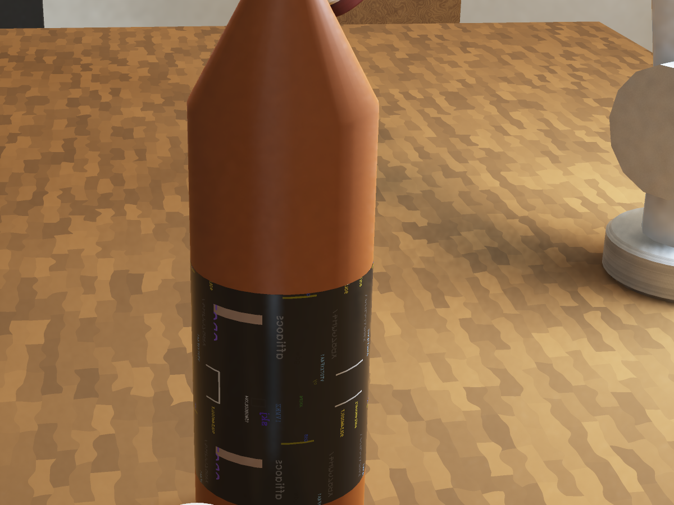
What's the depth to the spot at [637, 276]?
Around 947mm.

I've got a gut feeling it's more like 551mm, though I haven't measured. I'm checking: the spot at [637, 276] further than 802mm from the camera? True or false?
True.

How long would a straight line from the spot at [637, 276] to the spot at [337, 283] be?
Around 443mm.

